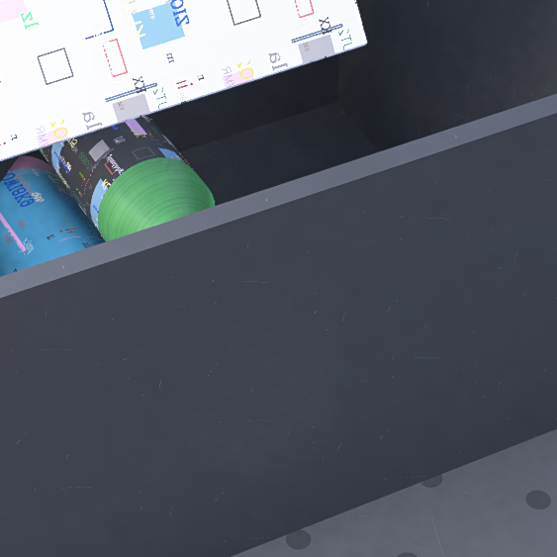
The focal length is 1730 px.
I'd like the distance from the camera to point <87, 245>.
About 85 cm from the camera.
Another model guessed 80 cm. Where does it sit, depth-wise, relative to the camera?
85 cm, roughly.
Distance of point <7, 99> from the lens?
That's 71 cm.
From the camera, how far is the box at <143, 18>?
Close to 71 cm.
